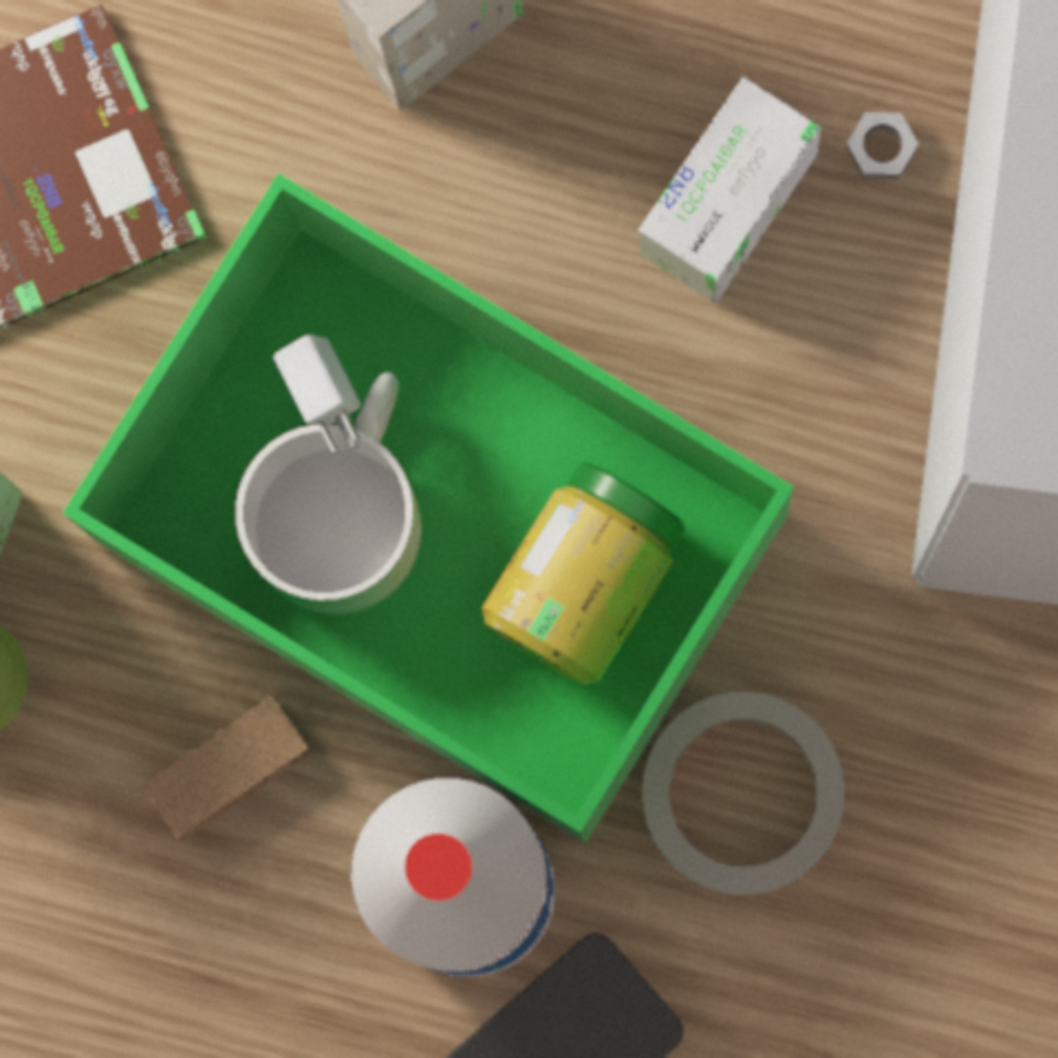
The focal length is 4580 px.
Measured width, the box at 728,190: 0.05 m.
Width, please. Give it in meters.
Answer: 0.05 m.
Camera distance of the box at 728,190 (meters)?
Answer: About 2.1 m.
